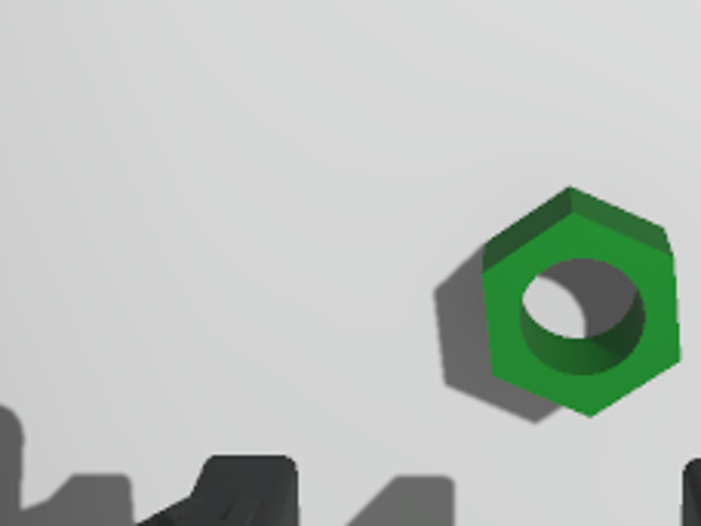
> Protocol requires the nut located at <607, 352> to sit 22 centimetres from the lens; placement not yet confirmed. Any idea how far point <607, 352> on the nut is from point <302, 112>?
5 centimetres
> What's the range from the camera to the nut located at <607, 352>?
18 centimetres
